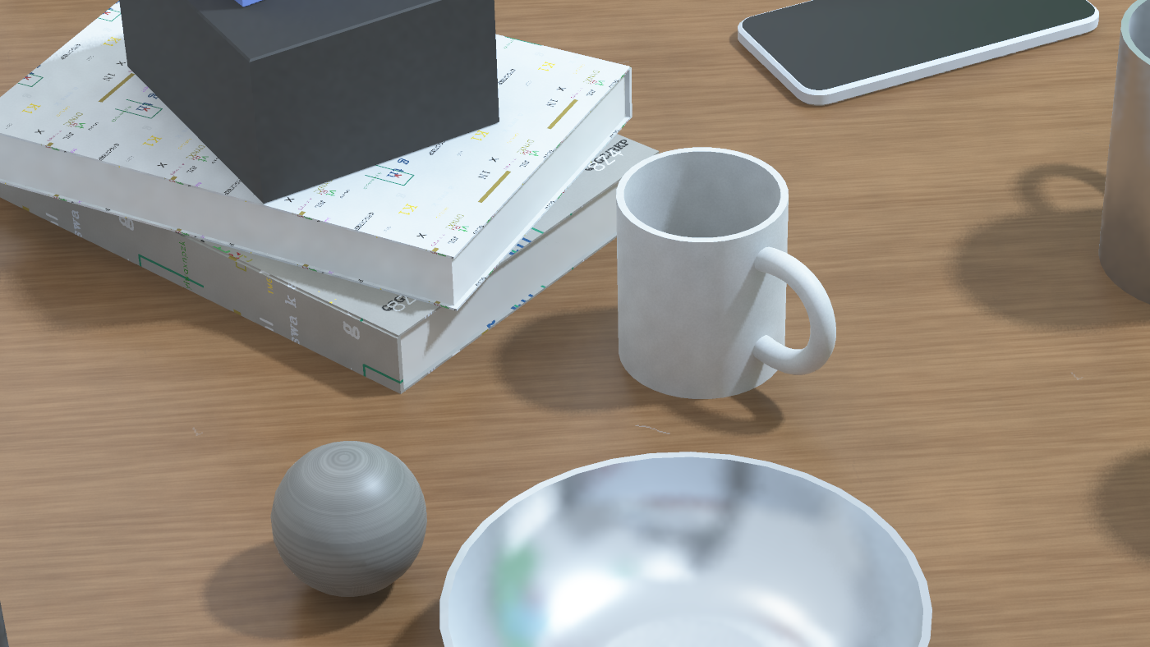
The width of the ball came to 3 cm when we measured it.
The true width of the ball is 3 cm.
